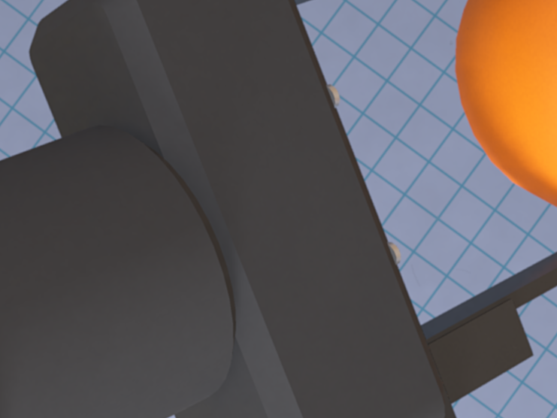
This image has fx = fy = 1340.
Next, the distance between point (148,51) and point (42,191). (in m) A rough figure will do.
About 0.03 m.
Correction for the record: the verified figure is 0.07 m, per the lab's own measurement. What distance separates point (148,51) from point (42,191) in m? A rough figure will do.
0.07 m.
